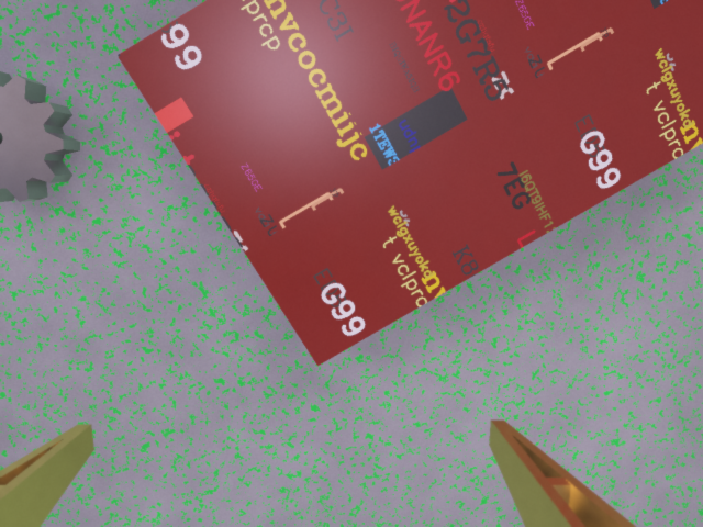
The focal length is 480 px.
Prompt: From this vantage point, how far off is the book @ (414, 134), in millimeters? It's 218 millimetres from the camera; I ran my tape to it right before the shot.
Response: 218

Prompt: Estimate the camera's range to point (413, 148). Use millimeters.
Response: 219

